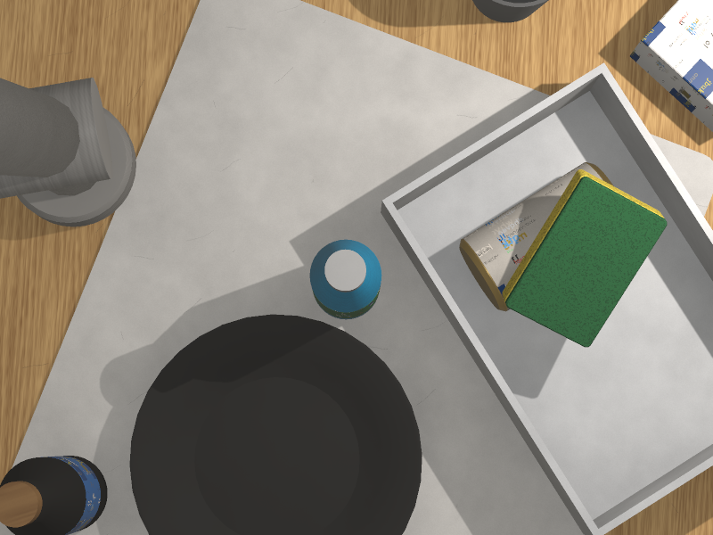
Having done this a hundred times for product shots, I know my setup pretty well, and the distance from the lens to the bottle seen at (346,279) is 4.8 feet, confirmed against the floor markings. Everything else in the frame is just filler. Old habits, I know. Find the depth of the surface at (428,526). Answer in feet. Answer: 5.2 feet
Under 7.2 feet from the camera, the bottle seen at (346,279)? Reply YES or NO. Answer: YES
